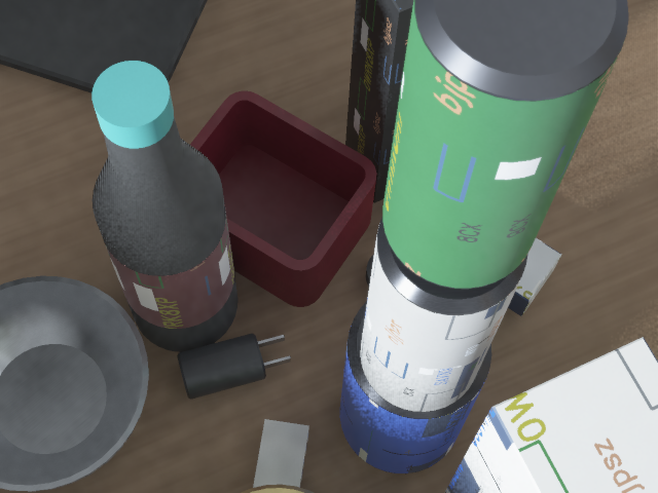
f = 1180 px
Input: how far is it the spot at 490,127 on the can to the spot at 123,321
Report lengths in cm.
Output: 37.1cm.
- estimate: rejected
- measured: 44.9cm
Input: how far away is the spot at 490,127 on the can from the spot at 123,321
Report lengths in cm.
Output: 44.9cm.
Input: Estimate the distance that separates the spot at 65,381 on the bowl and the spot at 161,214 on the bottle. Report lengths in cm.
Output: 21.2cm.
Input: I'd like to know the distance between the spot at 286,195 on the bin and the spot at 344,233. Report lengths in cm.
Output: 8.2cm.
